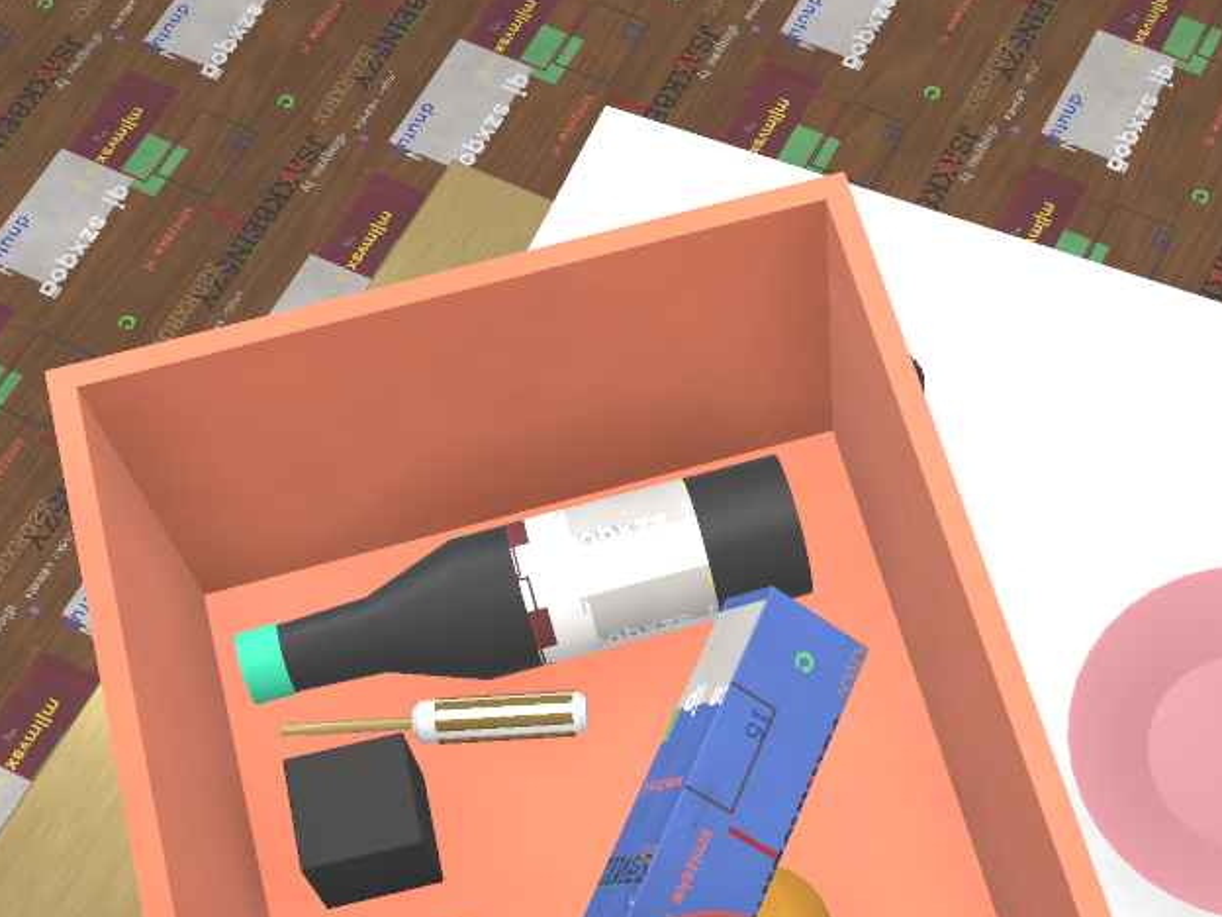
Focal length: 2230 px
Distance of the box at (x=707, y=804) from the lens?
796 mm.
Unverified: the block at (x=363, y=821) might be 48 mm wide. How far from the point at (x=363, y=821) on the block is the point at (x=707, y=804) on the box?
152 mm.
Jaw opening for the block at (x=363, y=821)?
52 mm.
